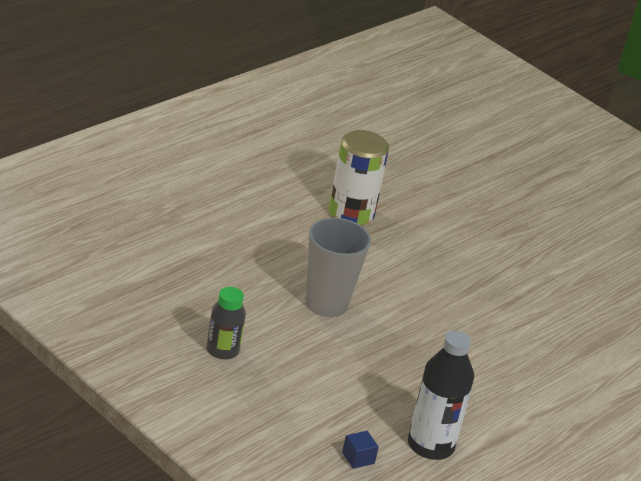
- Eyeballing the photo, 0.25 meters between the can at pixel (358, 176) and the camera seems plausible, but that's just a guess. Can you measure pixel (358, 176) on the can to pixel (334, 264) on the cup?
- 0.22 meters.
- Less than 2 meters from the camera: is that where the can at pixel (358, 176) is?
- No.
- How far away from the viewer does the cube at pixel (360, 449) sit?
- 2.09 meters.
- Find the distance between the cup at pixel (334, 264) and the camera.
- 2.26 meters.
